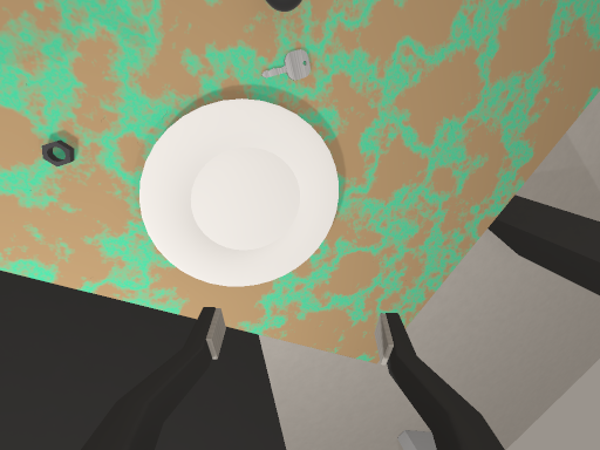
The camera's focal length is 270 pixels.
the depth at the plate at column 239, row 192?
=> 310 mm.
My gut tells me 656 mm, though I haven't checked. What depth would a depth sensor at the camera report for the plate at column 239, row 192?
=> 310 mm.
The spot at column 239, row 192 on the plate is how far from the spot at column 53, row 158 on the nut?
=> 166 mm.
